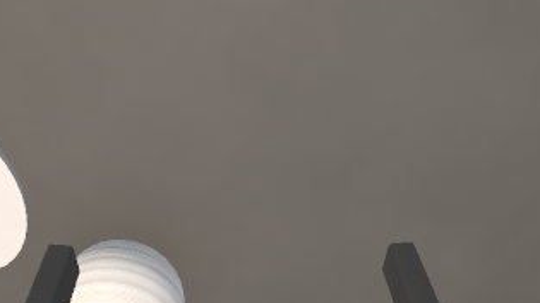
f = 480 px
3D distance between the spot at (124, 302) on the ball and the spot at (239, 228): 0.067 metres.
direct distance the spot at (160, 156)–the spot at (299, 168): 0.06 metres.
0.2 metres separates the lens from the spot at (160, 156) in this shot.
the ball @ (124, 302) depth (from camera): 0.177 metres.
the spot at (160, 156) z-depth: 0.2 metres.
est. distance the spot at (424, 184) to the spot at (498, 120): 0.046 metres.
